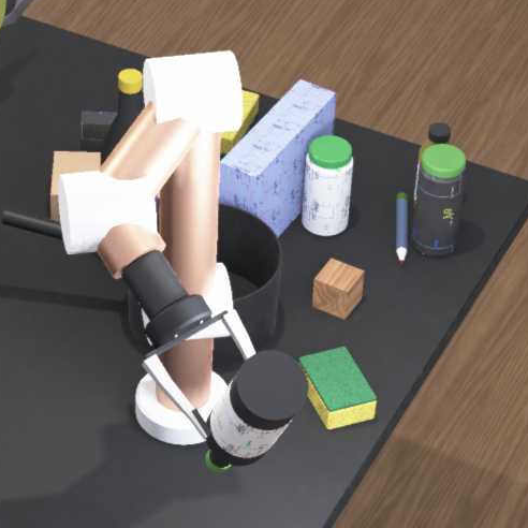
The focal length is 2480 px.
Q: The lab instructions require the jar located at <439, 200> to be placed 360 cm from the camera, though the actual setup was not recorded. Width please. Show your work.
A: Distance ≈ 329.9 cm
Endpoints: (416, 197), (462, 203)
Size in the image = √((462 - 416)² + (203 - 197)²) = 46 px
Physical size = distance · size in the image / focal length = 329.9 · 46 / 2480 = 6.1 cm
